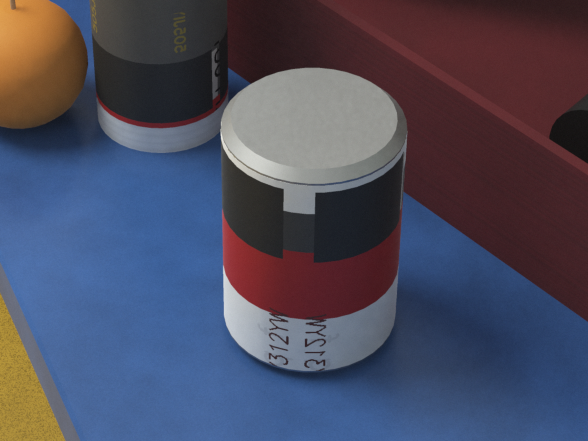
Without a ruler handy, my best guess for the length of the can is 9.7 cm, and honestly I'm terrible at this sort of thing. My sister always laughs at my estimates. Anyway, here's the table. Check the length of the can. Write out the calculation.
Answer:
Distance from the camera ≈ 76.1 cm
Endpoints: (314, 68), (314, 372)
Size in the image = 372 - 68 = 304 px
Focal length ≈ 1850 px
True size = distance from the camera * size in the image / focal length = 76.1 * 304 / 1850 = 12.5 cm
